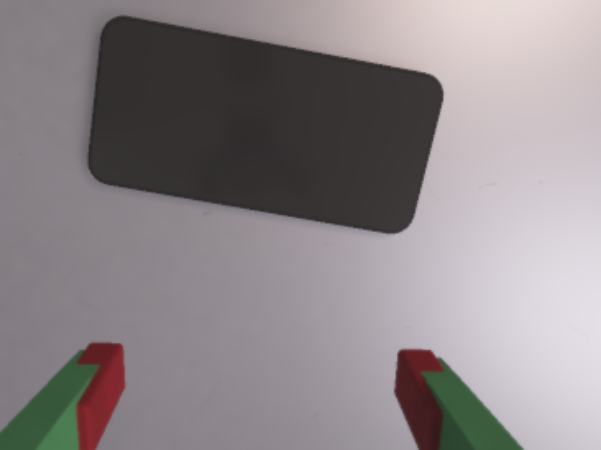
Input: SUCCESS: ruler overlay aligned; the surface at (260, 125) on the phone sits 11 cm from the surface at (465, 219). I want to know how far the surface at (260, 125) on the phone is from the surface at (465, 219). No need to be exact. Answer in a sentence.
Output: I'll go with the given 11 cm.
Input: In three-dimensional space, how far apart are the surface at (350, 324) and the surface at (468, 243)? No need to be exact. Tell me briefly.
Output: Straight line: 7 cm.
